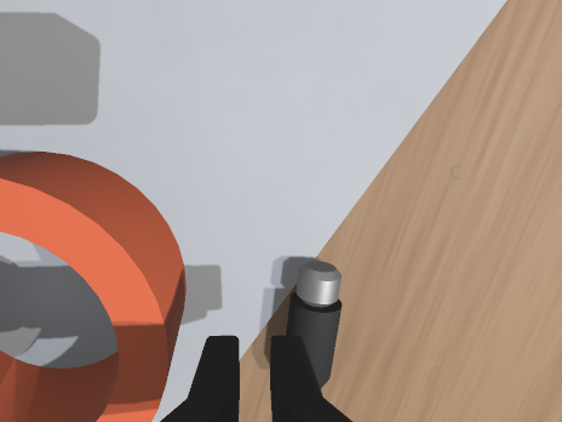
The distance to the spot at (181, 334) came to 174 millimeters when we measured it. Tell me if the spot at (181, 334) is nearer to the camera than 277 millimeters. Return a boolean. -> true
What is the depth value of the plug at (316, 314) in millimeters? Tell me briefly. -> It's 156 millimeters away.
